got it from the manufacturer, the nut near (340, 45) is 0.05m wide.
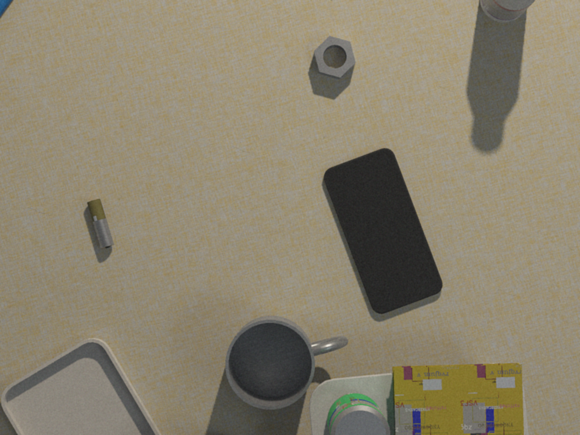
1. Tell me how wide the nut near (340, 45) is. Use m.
0.05 metres
